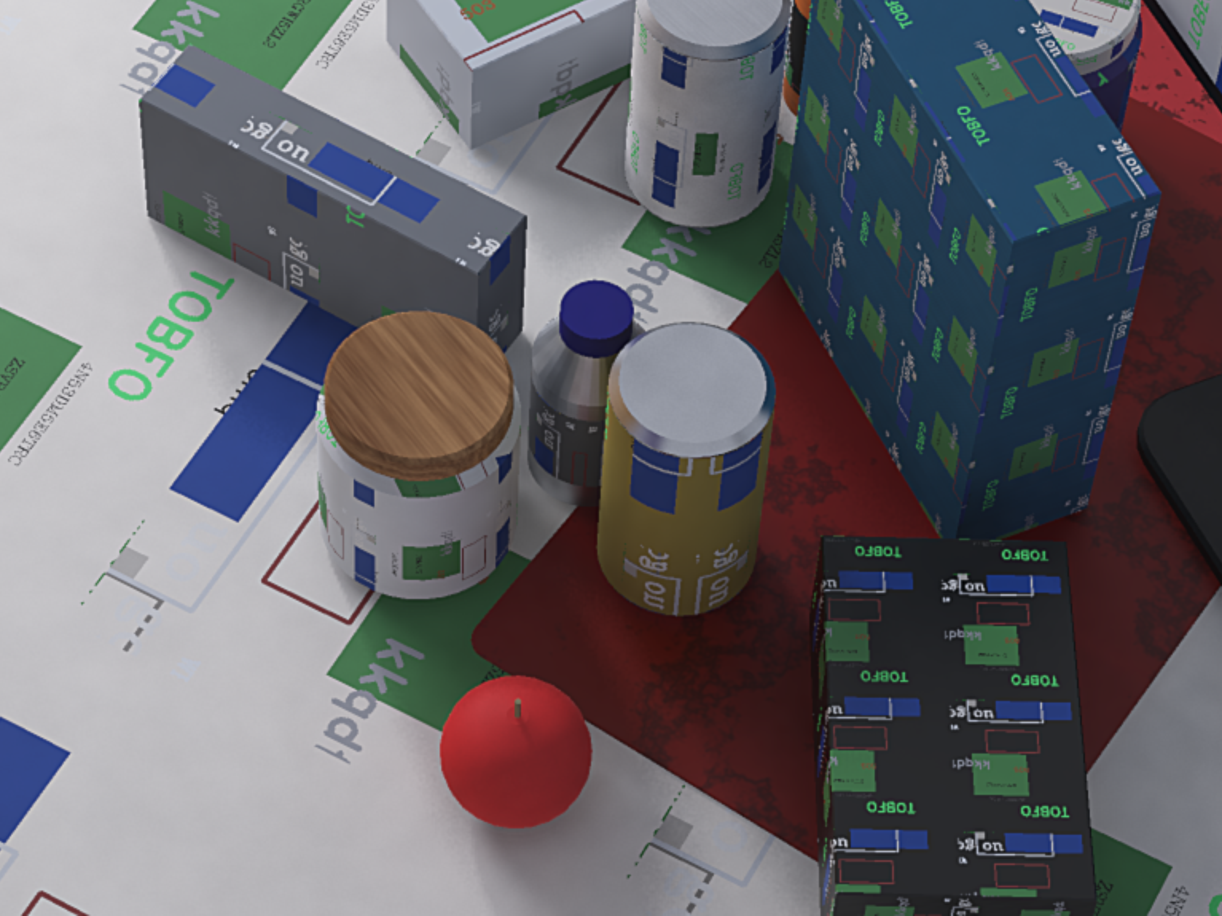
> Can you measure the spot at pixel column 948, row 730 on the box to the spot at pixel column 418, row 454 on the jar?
About 23 cm.
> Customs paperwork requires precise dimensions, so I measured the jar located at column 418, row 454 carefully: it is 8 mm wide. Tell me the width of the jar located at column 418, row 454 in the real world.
I think there's been a mix-up: it looks like 8 cm, not 8 mm.
